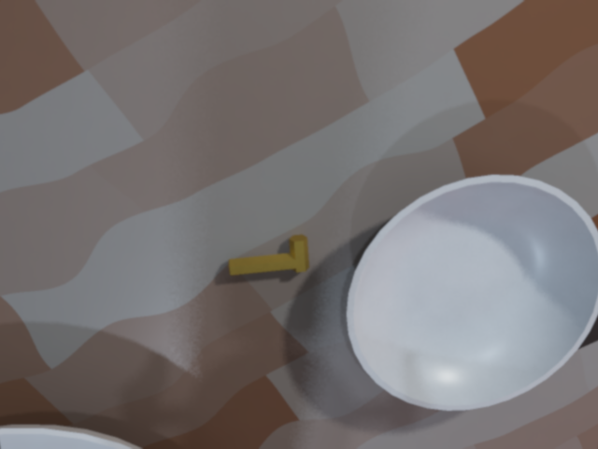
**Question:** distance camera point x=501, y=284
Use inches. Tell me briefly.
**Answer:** I'd say 10.8 inches.

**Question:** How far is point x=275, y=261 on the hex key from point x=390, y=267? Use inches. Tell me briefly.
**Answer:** 2.1 inches or so.

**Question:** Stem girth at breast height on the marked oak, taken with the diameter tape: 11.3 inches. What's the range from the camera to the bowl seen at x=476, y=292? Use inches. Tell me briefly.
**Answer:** It's roughly 10.8 inches from the lens.

